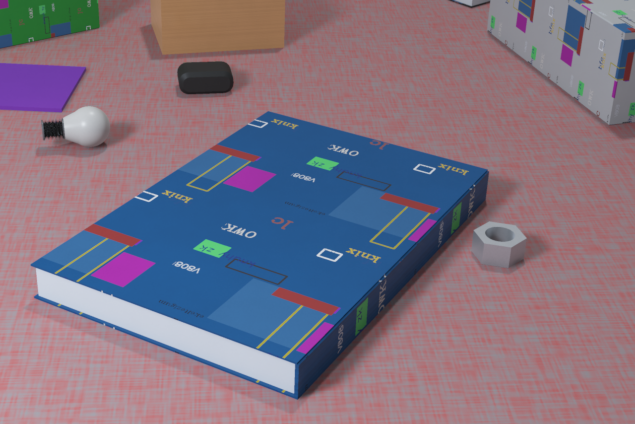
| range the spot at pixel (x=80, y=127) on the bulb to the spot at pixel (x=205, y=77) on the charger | 12.3 cm |
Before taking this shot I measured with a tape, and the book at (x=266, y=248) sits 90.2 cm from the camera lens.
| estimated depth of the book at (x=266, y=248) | 90.2 cm |
